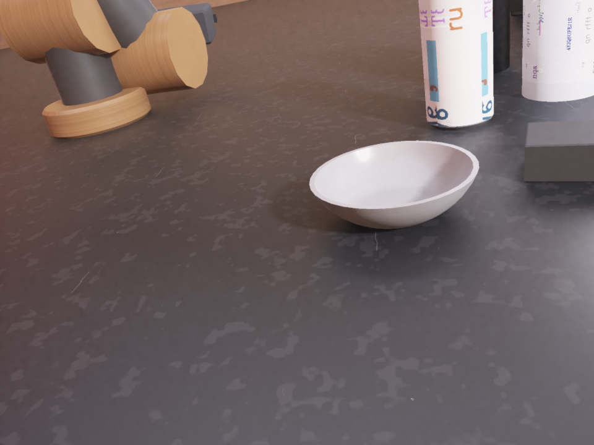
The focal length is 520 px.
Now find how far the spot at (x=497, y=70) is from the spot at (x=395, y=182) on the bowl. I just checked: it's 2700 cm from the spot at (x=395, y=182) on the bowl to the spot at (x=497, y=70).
Roughly 29 cm. The 2700 cm figure must have the wrong number or unit.
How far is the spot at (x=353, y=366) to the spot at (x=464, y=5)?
29 cm
